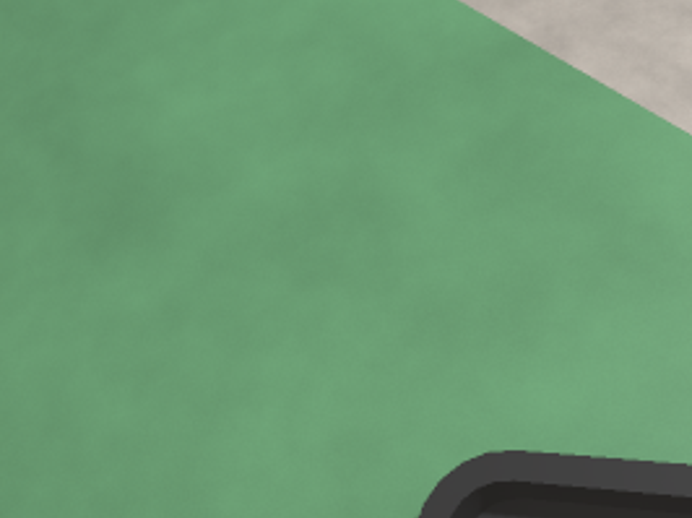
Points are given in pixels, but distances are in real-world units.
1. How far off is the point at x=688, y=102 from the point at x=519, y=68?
Close to 86.6 centimeters.
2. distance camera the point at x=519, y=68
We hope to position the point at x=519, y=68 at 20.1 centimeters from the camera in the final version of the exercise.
Its depth is about 28.3 centimeters.
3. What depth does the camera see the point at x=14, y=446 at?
Roughly 27.6 centimeters.
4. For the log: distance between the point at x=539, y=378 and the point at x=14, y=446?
About 17.6 centimeters apart.
